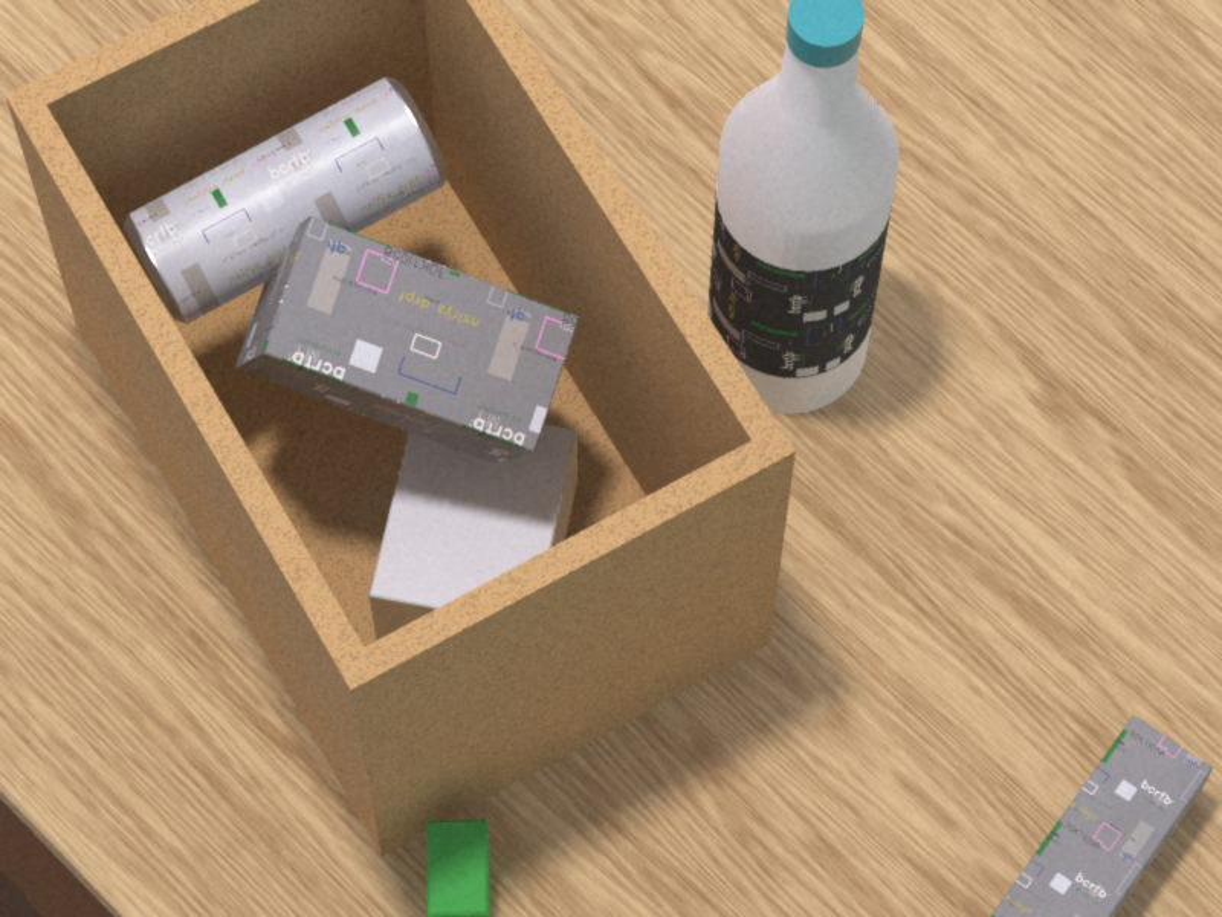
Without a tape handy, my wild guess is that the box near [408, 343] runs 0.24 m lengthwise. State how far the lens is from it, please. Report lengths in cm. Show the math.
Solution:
True span ≈ 13.2 cm
Edges: (263, 289), (552, 394)
Span in pixels = √((552 − 263)² + (394 − 289)²) = 307 px
Focal length ≈ 3540 px
Depth = focal length × true span / span in pixels = 3540 × 13.2 / 307 = 152.2 cm
